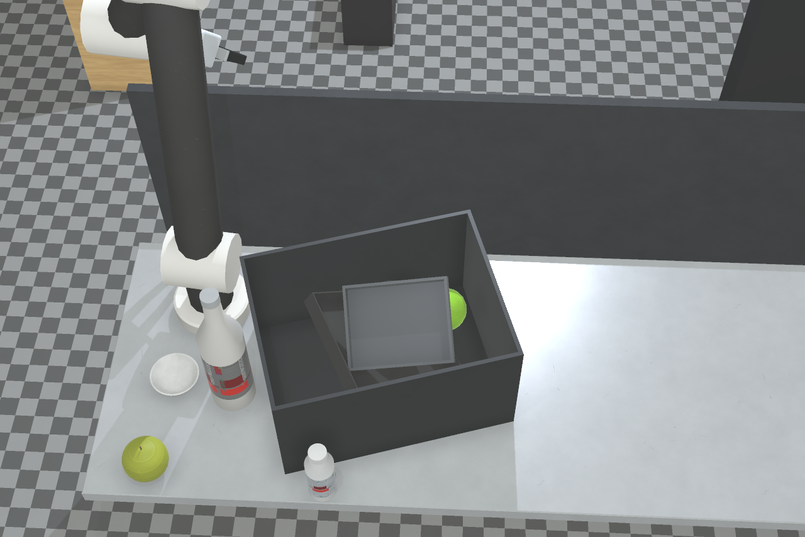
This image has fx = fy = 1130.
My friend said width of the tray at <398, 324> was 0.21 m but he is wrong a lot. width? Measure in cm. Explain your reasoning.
Distance ~ 182.5 cm
Endpoints: (345, 327), (451, 319)
Size in pixels = sqrt((451 - 345)**2 + (327 - 319)**2) = 106 px
Actual size = distance * size in pixels / focal length = 182.5 * 106 / 1130 = 17.1 cm
